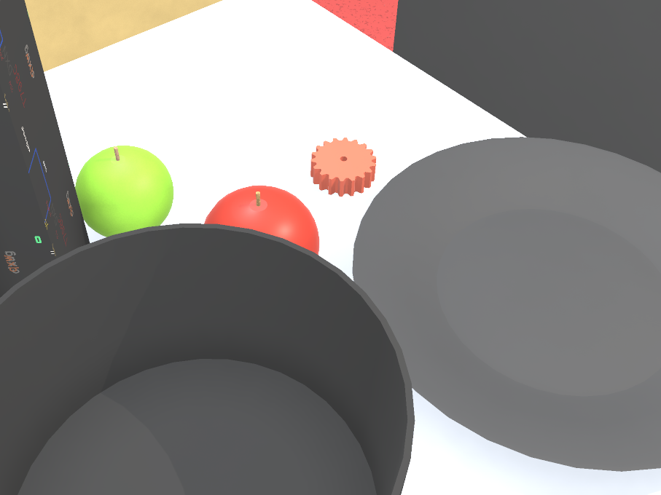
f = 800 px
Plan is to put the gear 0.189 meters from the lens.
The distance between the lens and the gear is 0.58 meters.
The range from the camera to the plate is 0.51 meters.
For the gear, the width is 0.047 meters.
